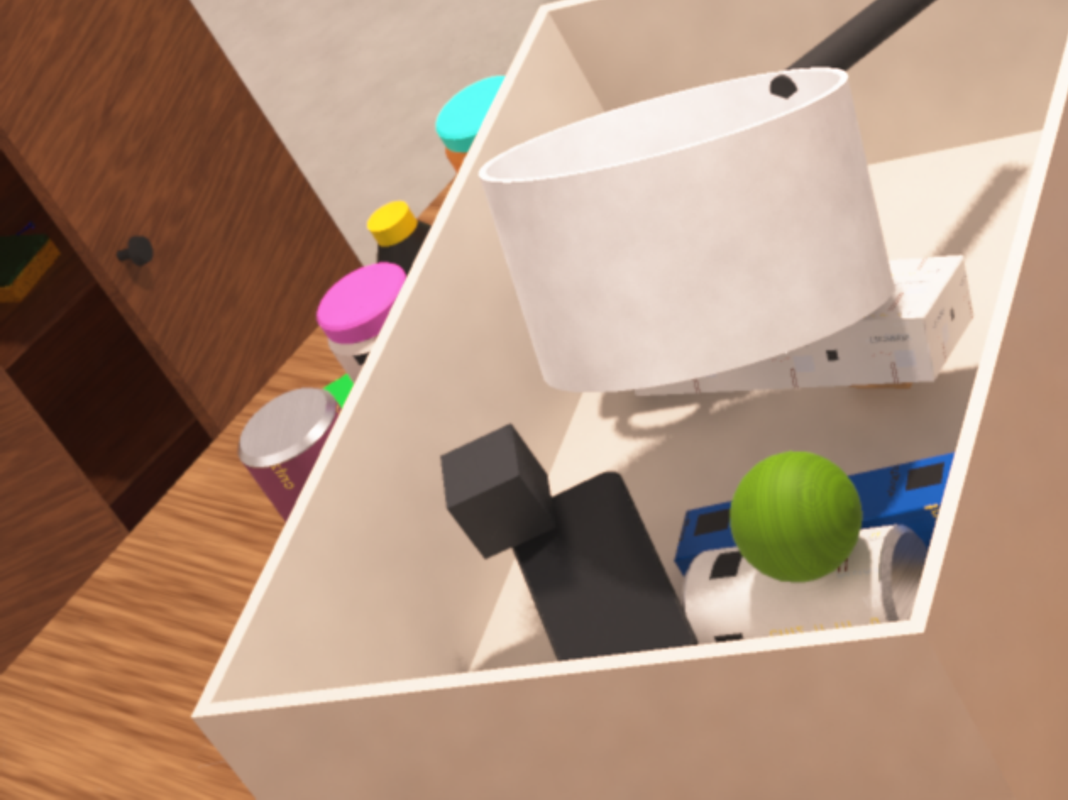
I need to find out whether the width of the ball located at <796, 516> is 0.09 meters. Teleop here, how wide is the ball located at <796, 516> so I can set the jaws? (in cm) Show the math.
Depth ≈ 142.1 cm
Edge pixels: (749, 563), (841, 471)
Size in the image = √((841 - 749)² + (563 - 471)²) = 130 px
Focal length ≈ 2840 px
Actual size = depth · size in the image / focal length = 142.1 · 130 / 2840 = 6.5 cm
